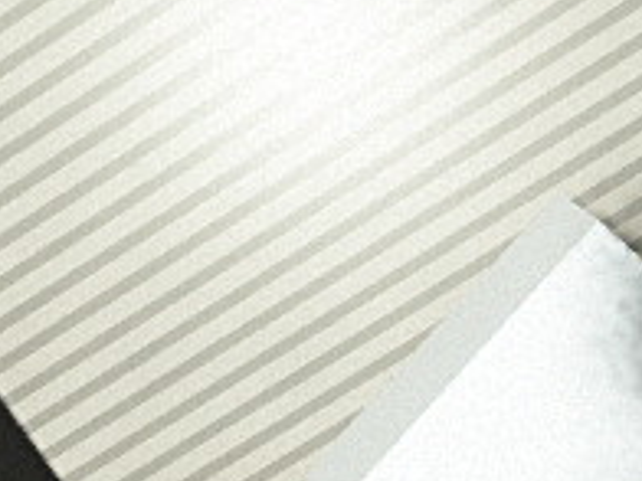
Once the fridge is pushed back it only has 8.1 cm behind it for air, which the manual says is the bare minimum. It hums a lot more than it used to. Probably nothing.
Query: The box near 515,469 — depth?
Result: I'd estimate 17.9 cm.
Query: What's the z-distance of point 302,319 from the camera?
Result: Close to 26.5 cm.
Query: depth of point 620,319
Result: I'd say 17.4 cm.
